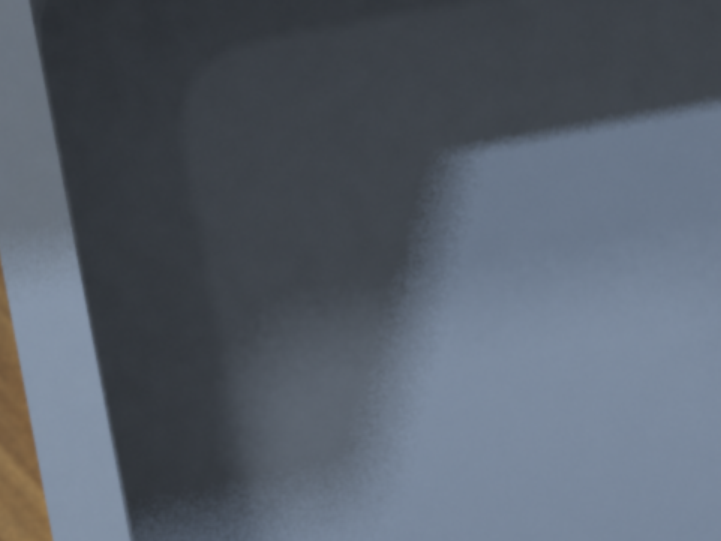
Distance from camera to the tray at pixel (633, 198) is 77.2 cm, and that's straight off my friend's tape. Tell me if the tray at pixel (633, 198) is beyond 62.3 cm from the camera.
yes
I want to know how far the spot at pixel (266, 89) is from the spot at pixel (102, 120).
1.8 cm
